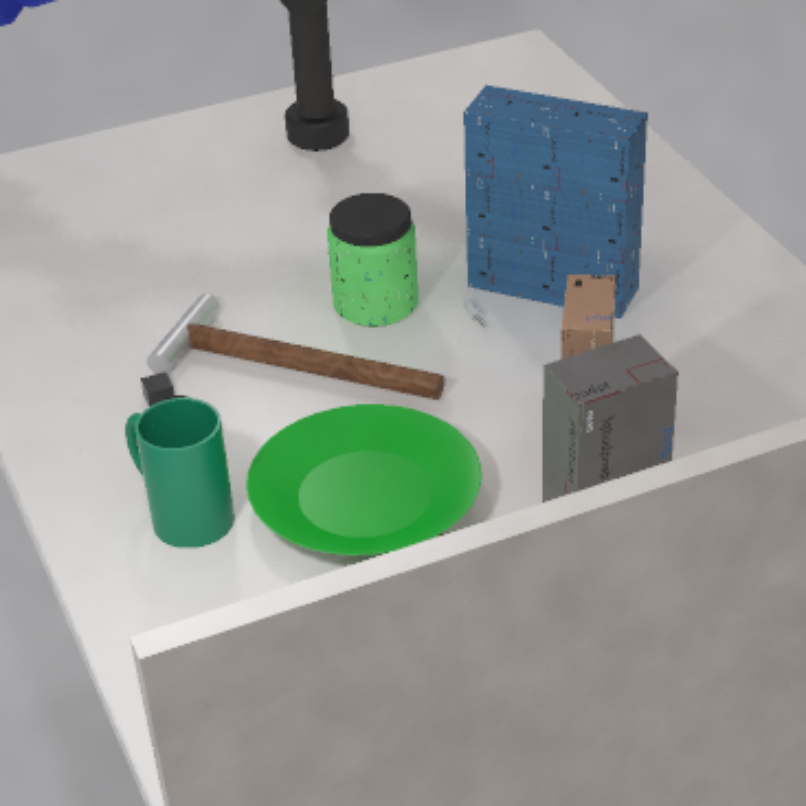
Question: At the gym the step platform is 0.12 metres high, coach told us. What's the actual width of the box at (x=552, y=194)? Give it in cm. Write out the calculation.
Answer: Depth ≈ 175.7 cm
Opposite edges: (466, 197), (642, 206)
Size in the image = √((642 - 466)² + (206 - 197)²) = 176 px
Focal length ≈ 1780 px
Actual size = depth × size in the image / focal length = 175.7 × 176 / 1780 = 17.4 cm
